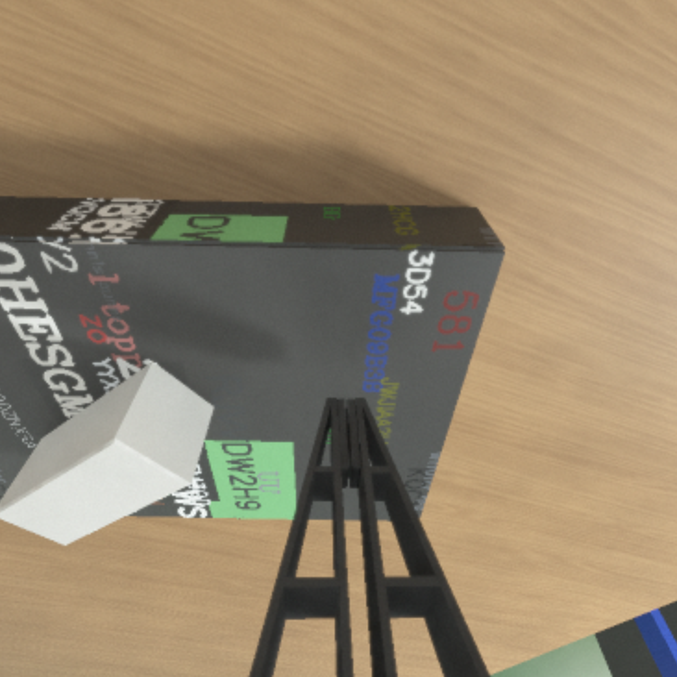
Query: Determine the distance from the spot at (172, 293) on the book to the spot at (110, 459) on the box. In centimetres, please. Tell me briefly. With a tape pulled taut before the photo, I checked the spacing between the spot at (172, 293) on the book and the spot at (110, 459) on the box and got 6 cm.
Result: Straight line: 6 cm.
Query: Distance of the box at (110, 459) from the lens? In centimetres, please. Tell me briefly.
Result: 13.6 cm.
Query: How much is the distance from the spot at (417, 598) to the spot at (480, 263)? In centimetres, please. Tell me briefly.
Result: I get 9.9 cm.
